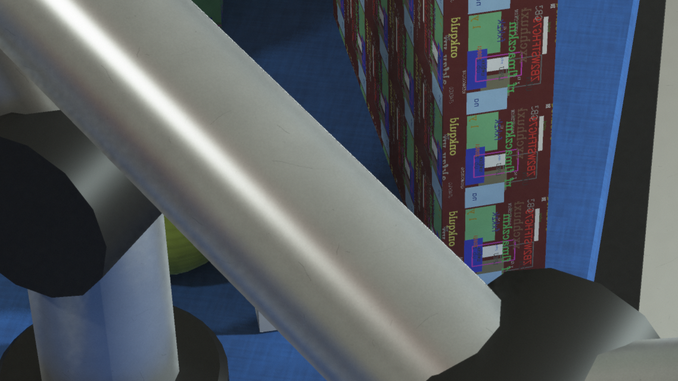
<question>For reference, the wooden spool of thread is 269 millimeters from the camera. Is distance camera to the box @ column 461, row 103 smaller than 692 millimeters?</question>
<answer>no</answer>
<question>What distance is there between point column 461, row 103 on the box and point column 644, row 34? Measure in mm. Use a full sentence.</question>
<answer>The 3D distance between point column 461, row 103 on the box and point column 644, row 34 comes to 631 millimeters.</answer>
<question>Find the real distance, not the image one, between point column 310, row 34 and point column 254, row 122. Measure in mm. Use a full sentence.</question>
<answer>The 3D distance between point column 310, row 34 and point column 254, row 122 comes to 533 millimeters.</answer>
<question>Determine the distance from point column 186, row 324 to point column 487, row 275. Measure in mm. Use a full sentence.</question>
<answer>The straight-line distance between point column 186, row 324 and point column 487, row 275 is 164 millimeters.</answer>
